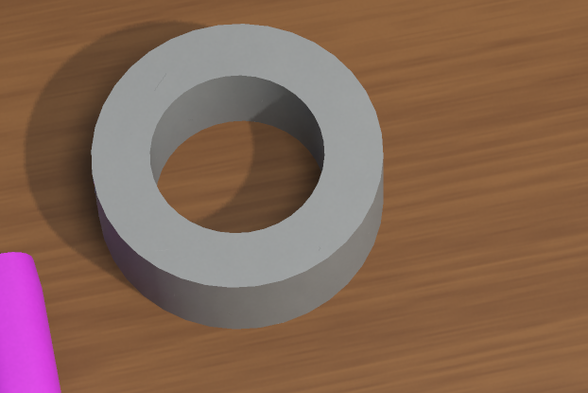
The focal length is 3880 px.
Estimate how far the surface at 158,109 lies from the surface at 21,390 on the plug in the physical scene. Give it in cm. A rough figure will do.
6
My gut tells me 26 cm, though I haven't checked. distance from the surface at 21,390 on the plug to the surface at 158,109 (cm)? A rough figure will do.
6
